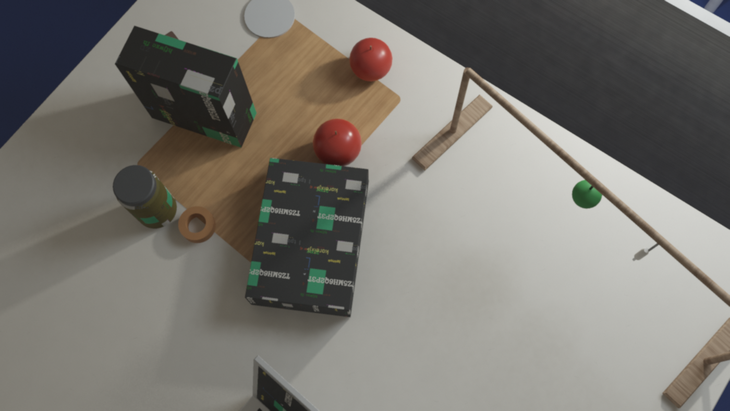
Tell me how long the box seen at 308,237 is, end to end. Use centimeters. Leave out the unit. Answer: 22.6
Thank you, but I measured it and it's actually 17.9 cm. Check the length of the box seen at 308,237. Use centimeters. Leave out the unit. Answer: 17.9
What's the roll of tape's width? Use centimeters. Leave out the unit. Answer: 4.8
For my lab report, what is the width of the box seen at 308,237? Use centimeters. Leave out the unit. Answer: 12.3
